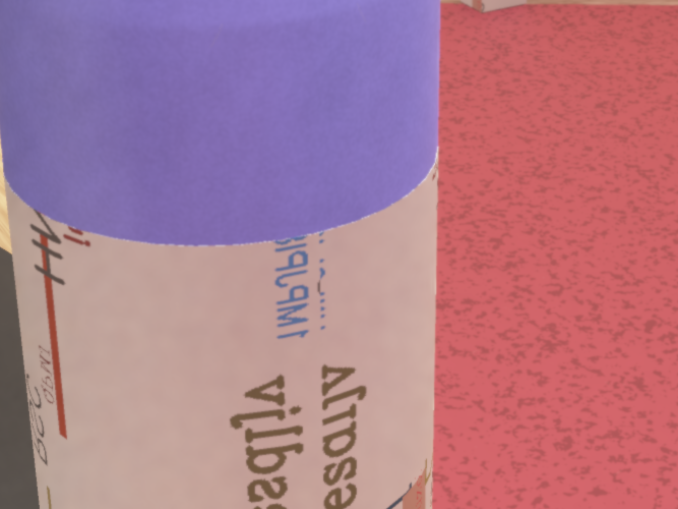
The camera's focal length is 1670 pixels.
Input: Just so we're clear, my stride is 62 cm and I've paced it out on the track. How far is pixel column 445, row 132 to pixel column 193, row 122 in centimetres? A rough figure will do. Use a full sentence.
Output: Measured point to point, pixel column 445, row 132 and pixel column 193, row 122 are 208 cm apart.
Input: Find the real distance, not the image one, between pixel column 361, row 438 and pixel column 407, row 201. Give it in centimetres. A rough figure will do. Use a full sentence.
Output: The 3D distance between pixel column 361, row 438 and pixel column 407, row 201 comes to 4 cm.
